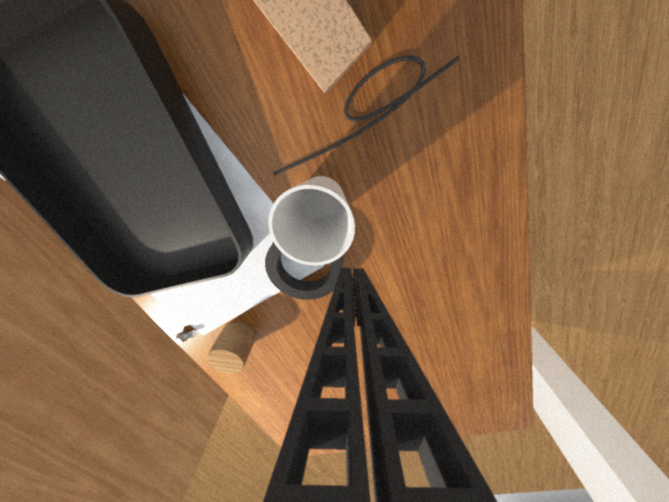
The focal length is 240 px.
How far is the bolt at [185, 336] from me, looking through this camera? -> 42.3 centimetres
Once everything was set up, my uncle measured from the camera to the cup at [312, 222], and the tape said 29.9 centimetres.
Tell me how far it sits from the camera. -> 29.9 centimetres
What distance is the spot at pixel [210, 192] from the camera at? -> 26.5 centimetres
